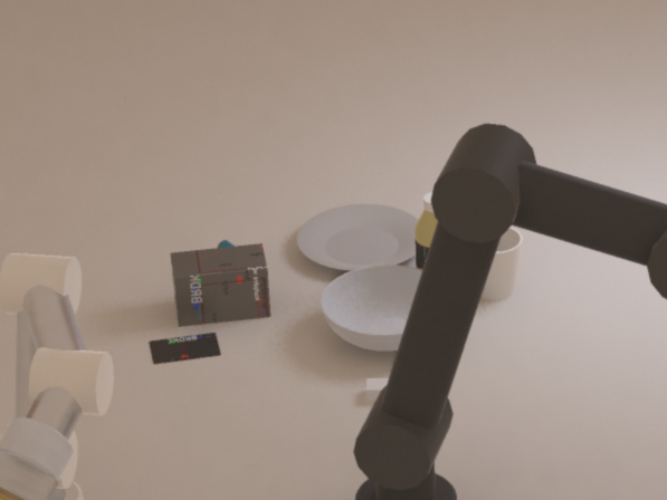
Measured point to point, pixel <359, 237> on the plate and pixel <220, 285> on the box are 0.9 ft apart.
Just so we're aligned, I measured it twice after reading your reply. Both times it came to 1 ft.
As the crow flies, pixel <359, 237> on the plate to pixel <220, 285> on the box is 1 ft.
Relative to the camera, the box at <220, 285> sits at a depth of 11.2 ft.
